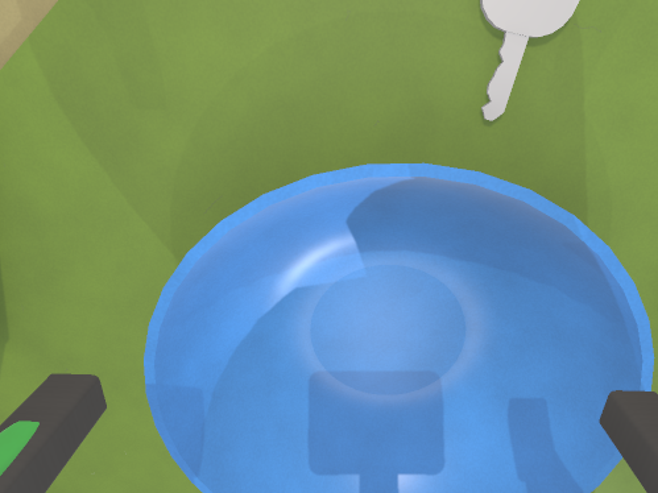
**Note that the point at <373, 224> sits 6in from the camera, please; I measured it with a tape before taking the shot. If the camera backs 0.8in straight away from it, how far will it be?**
6.8in

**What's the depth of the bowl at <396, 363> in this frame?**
About 7.2in

